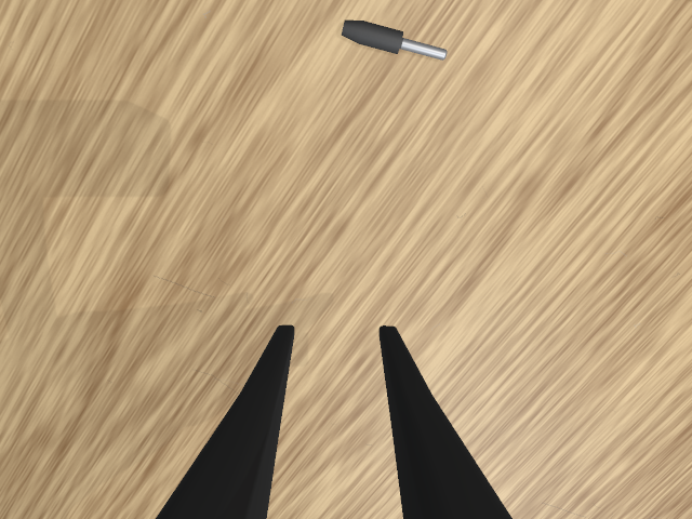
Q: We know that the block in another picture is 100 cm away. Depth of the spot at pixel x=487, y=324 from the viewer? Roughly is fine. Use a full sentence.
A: The spot at pixel x=487, y=324 has a depth from the camera of 24 cm.
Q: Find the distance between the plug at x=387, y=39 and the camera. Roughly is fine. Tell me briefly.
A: The camera depth at the plug at x=387, y=39 is 19 cm.
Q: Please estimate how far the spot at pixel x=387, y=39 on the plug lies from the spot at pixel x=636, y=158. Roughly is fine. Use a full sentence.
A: Measured point to point, the spot at pixel x=387, y=39 on the plug and the spot at pixel x=636, y=158 are 12 cm apart.
